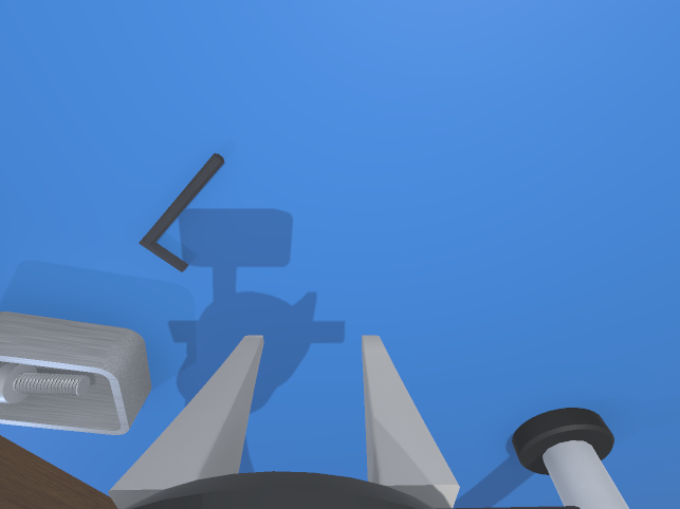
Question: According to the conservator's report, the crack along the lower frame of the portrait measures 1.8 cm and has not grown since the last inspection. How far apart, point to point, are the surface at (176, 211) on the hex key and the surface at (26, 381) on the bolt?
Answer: 19.7 cm

